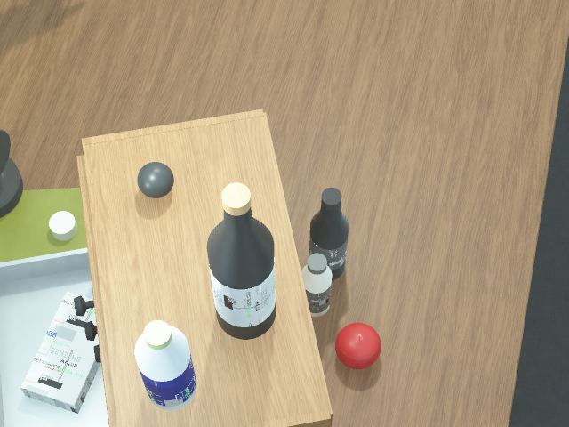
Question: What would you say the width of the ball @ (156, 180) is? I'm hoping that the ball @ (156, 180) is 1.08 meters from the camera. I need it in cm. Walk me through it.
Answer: Distance ≈ 146.3 cm
Edges: (142, 167), (168, 192)
Size in the image = √((168 − 142)² + (192 − 167)²) = 36 px
Focal length ≈ 1110 px
Actual size = distance × size in the image / focal length = 146.3 × 36 / 1110 = 4.7 cm
